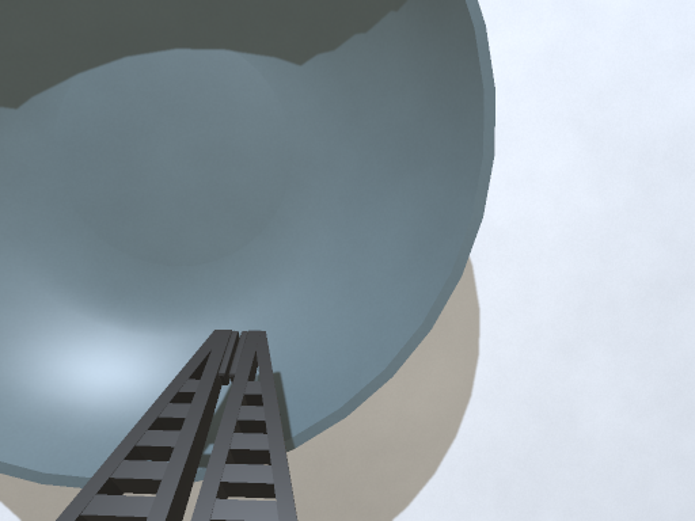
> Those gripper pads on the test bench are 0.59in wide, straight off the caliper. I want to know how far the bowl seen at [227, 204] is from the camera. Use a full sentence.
In camera coordinates, the bowl seen at [227, 204] has a depth of 5.2in.
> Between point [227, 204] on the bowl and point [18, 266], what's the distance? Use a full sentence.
The vector from point [227, 204] on the bowl to point [18, 266] has a length of 2.6in.
